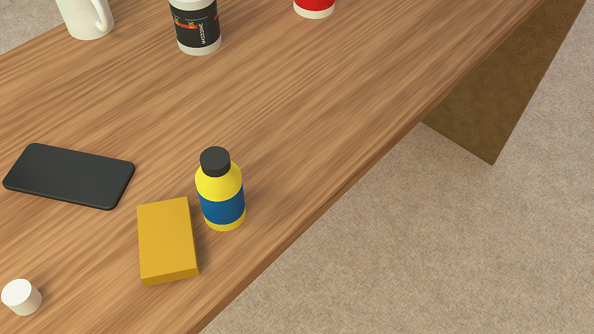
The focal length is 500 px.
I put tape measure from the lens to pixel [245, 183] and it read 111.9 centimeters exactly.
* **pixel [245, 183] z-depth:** 111.9 centimeters
